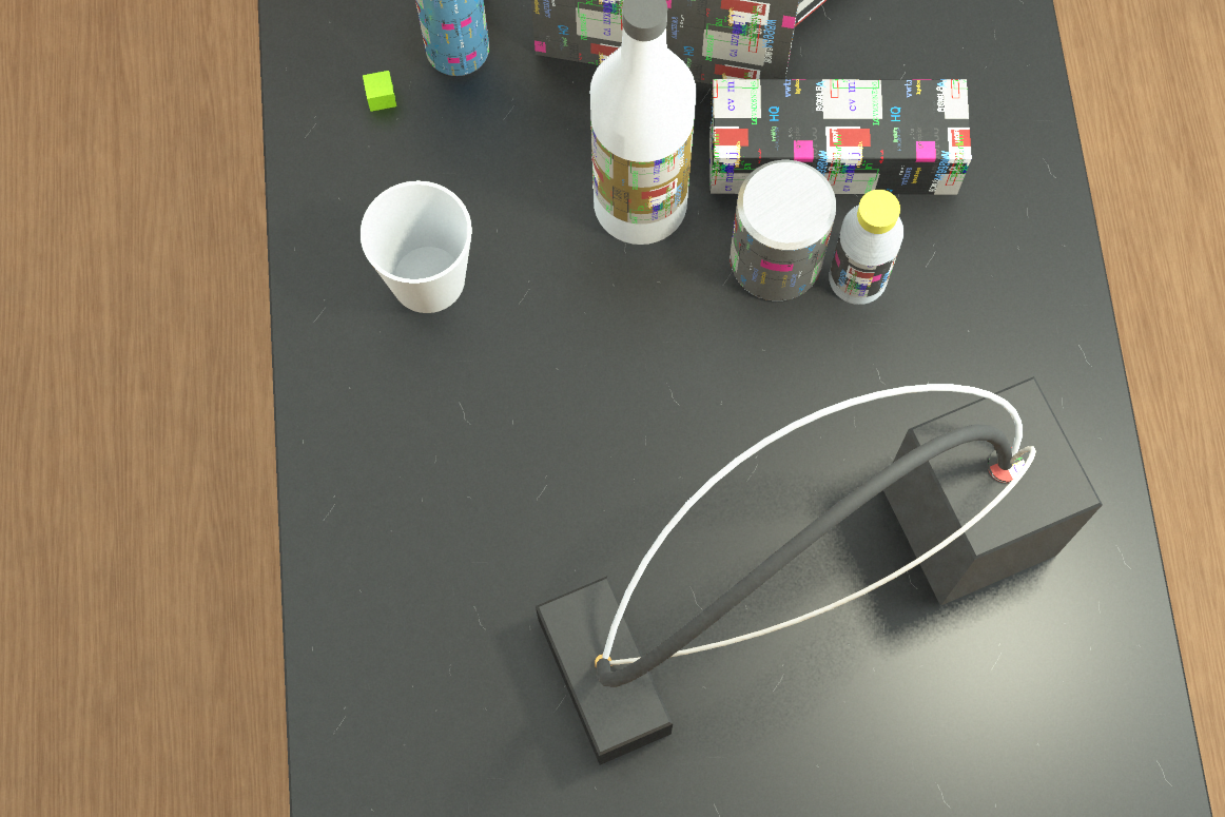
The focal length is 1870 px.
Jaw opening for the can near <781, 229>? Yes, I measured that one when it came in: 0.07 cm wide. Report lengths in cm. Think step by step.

0.07 cm can't be right, so I'll go by the picture.
Depth ≈ 139.2 cm
Edges: (734, 223), (829, 237)
Apparent size = √((829 - 734)² + (237 - 223)²) = 96 px
Actual size = depth · apparent size / focal length = 139.2 · 96 / 1870 = 7.1 cm
